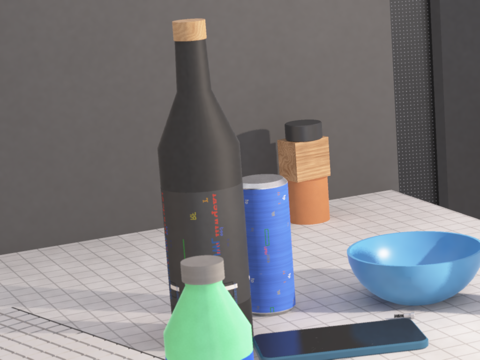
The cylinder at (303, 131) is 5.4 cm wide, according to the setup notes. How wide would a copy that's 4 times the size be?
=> Going by the figure you gave, it's 21.6 cm.
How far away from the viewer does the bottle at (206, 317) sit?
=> The depth is 116 cm.
